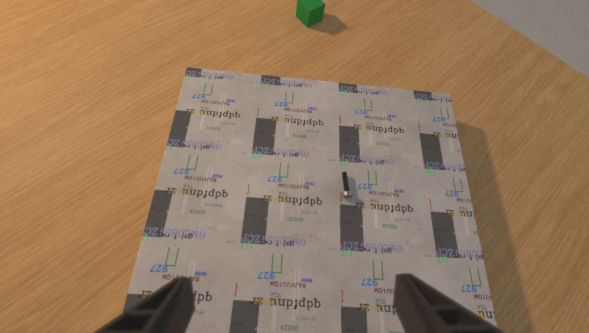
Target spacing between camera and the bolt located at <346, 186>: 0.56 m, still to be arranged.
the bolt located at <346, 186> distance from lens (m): 0.22
